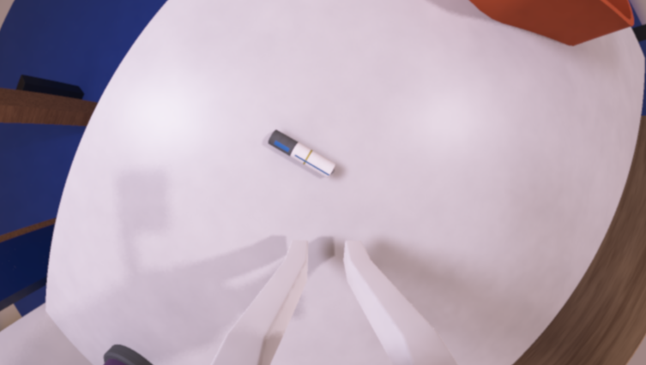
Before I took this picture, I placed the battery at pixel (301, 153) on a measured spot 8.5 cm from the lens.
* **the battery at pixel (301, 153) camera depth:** 8.5 cm
